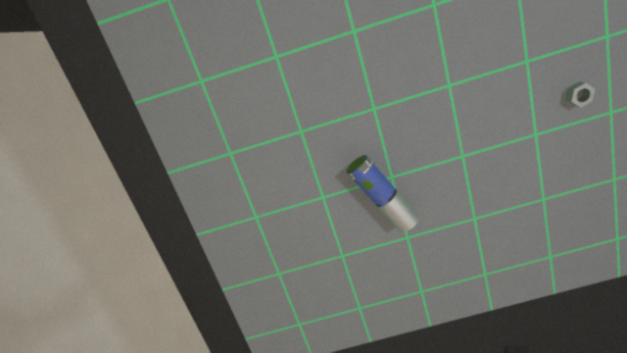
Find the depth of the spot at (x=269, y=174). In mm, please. 336
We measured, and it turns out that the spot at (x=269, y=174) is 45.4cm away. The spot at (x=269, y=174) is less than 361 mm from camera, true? No.
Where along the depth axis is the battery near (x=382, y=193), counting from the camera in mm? 435
